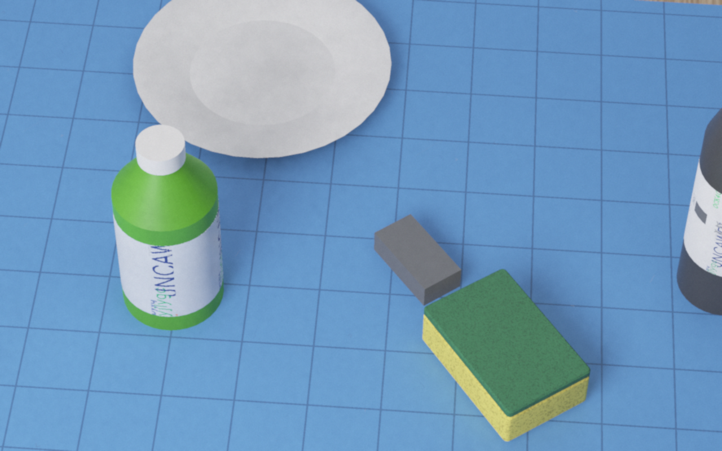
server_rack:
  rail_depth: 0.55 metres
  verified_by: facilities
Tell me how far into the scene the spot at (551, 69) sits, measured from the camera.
Approximately 1.55 metres.
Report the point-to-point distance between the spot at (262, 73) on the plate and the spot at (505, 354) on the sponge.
Approximately 0.32 metres.
